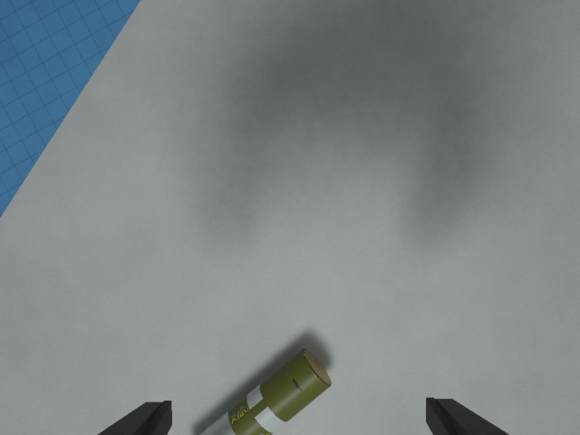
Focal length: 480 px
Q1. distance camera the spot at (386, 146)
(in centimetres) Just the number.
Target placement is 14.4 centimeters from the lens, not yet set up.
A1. 19.6

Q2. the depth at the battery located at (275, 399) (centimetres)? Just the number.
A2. 18.7

